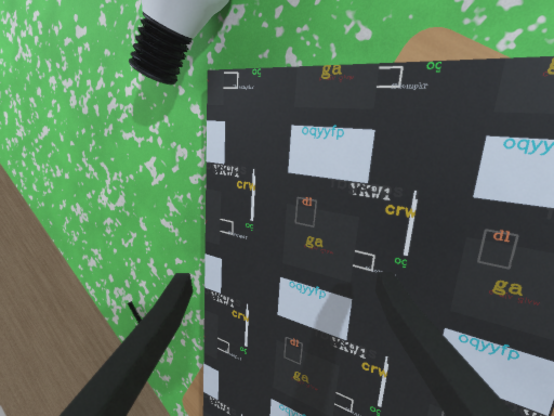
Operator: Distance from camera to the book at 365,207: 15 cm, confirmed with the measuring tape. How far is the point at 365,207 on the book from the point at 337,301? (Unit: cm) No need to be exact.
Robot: approximately 5 cm
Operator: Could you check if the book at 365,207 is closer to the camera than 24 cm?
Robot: yes
